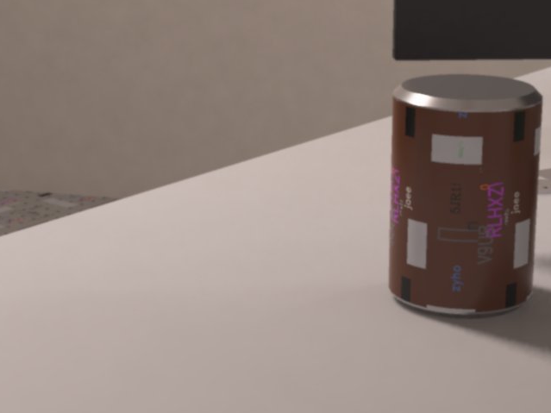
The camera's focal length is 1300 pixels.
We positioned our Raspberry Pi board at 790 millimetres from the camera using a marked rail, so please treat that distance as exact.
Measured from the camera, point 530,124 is 620 millimetres away.
